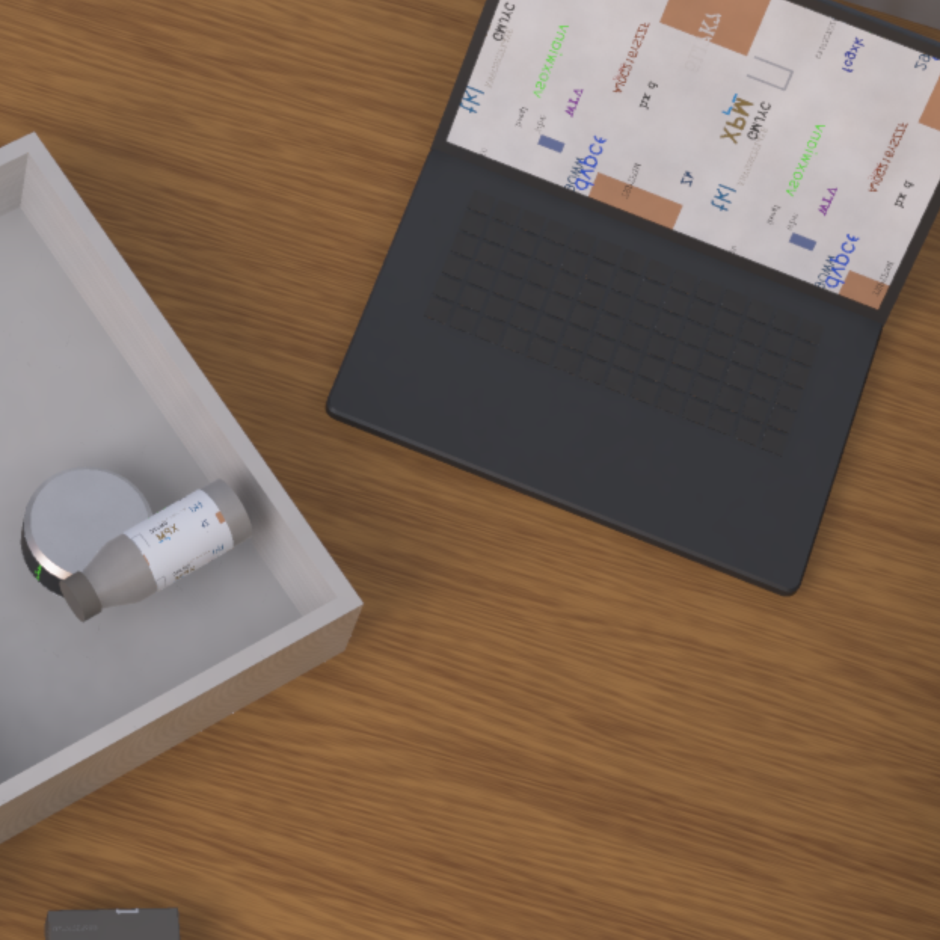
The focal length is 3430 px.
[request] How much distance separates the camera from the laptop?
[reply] 2.41 meters.
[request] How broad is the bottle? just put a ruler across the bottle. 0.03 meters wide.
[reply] Using the given value, 0.03 meters.
